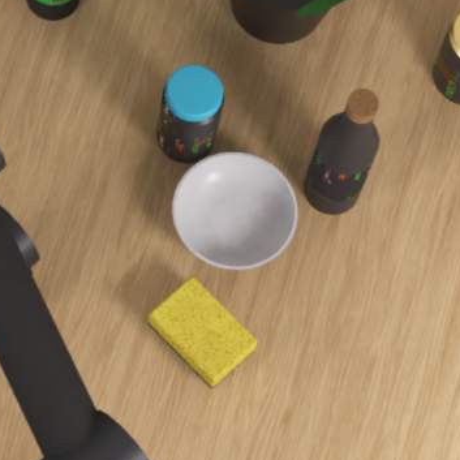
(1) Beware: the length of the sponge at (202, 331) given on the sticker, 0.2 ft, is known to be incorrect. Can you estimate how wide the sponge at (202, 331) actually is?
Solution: 0.2 ft
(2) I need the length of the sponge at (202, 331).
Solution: 0.3 ft
